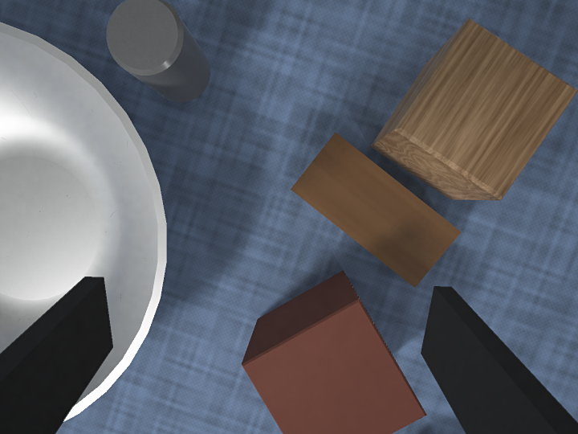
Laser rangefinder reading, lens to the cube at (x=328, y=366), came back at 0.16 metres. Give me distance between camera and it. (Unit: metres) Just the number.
0.16
